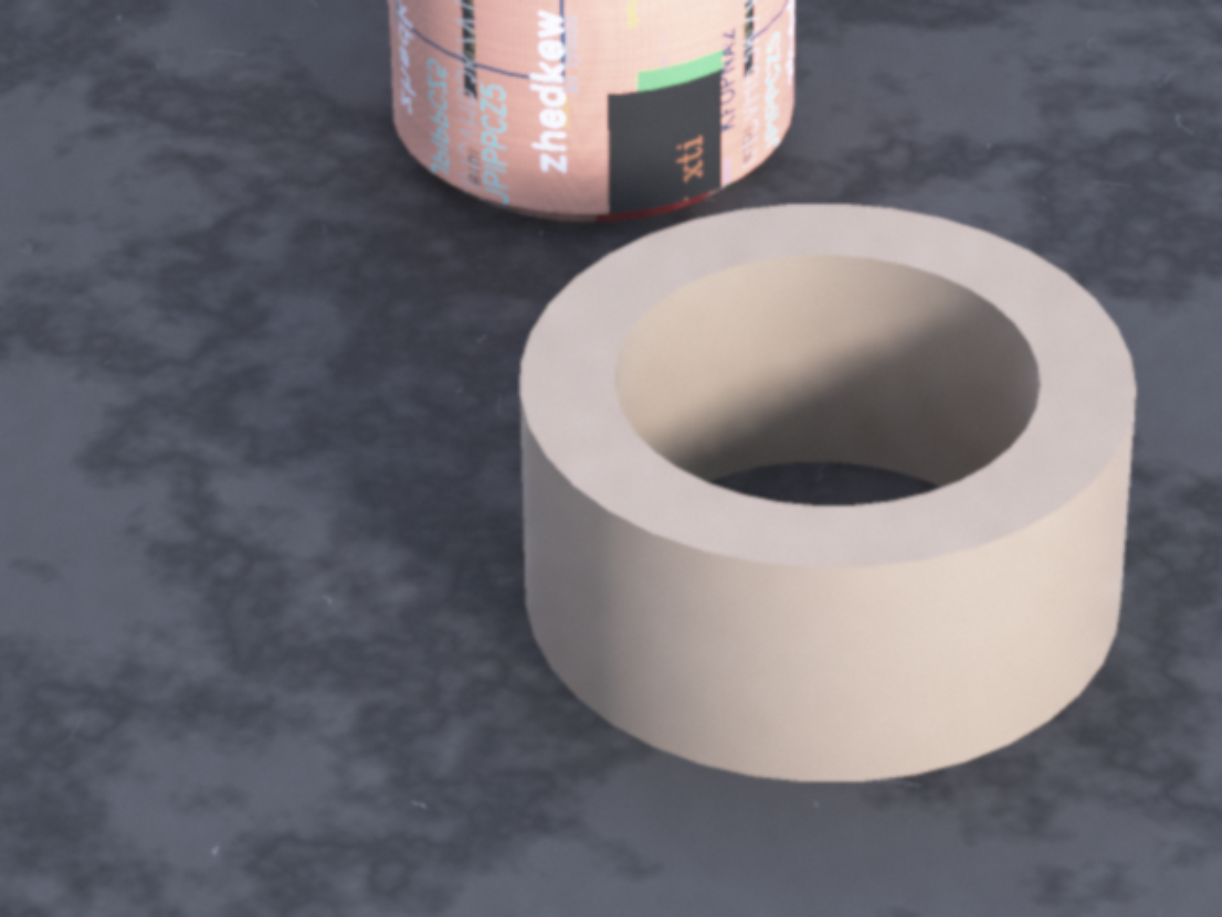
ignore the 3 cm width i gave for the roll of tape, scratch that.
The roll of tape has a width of 11 cm.
